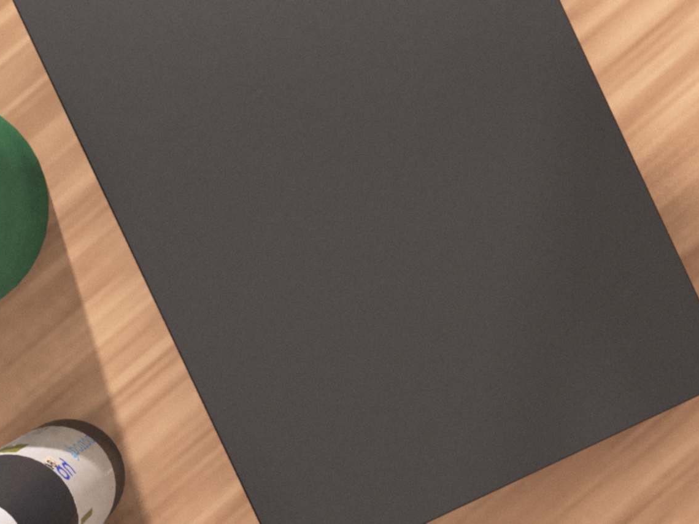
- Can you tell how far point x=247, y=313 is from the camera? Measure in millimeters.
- 313 mm
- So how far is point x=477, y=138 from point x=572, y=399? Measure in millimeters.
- 93 mm
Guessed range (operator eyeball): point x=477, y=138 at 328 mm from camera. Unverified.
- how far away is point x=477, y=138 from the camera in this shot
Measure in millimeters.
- 312 mm
